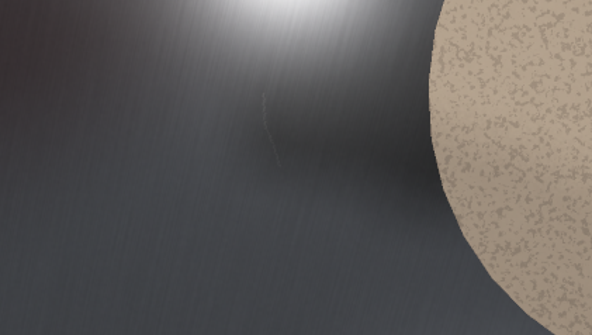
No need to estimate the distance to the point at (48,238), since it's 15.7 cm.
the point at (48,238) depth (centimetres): 15.7
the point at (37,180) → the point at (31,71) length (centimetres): 1.8
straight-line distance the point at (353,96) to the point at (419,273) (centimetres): 3.1
